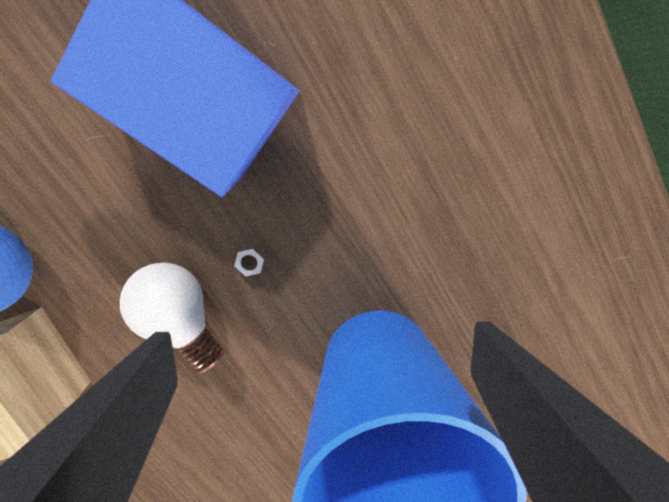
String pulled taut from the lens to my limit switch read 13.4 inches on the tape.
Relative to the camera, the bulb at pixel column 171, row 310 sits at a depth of 7.4 inches.
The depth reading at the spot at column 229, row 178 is 6.4 inches.
